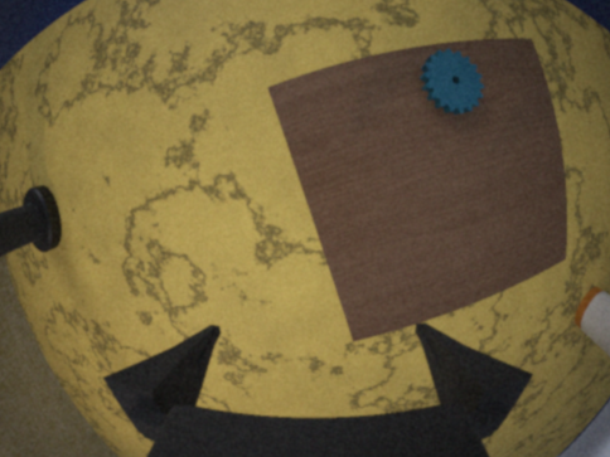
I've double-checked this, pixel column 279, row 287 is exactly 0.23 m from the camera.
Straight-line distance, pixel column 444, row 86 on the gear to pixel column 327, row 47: 0.095 m.
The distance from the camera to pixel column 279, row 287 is 0.23 m.
